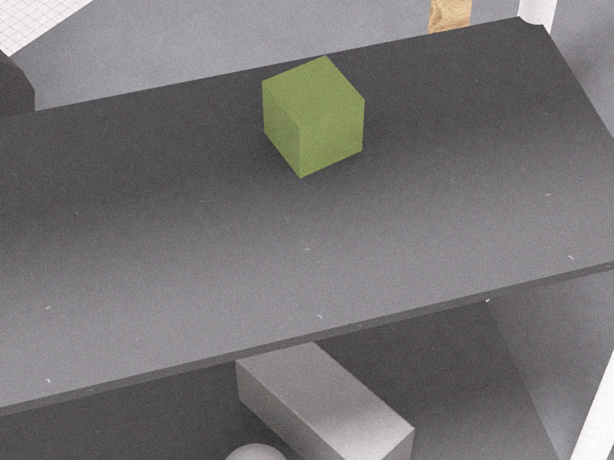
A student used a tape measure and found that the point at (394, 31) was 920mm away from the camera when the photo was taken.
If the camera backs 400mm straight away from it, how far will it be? Going by the figure you gave, it's 1320mm.
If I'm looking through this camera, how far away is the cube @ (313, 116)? 475mm from the camera.
